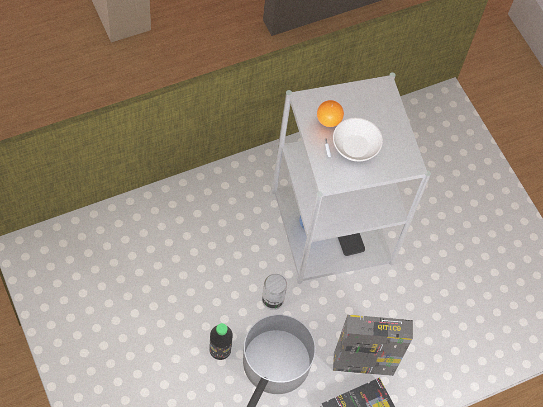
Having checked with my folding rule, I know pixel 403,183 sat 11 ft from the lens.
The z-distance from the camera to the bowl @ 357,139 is 9.1 ft.
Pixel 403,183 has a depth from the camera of 11 ft.
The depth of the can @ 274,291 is 9.9 ft.
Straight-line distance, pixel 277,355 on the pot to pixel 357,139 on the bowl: 2.3 ft.
